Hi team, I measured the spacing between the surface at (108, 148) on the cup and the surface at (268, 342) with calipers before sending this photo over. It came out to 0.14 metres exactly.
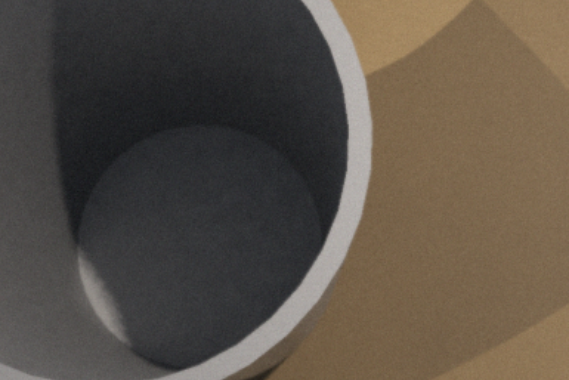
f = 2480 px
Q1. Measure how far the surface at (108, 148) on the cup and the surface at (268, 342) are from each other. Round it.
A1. 0.14 metres

